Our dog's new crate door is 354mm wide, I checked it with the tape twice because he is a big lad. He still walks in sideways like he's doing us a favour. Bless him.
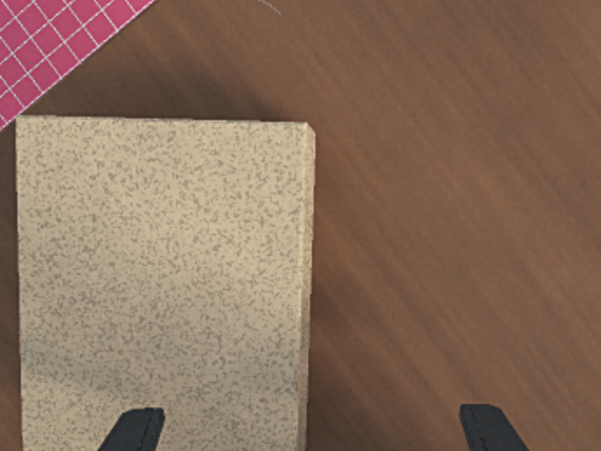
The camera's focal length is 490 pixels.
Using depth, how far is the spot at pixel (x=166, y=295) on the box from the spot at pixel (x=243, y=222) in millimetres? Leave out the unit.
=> 27
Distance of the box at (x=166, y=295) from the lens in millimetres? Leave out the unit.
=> 125
